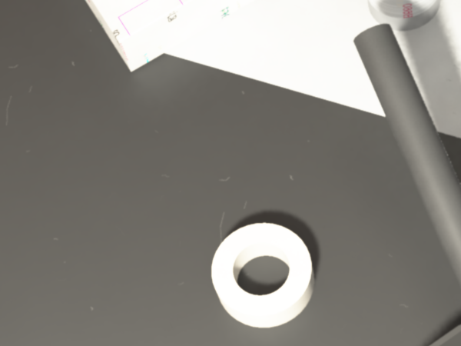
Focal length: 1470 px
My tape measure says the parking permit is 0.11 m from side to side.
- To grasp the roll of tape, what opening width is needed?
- 0.054 m.
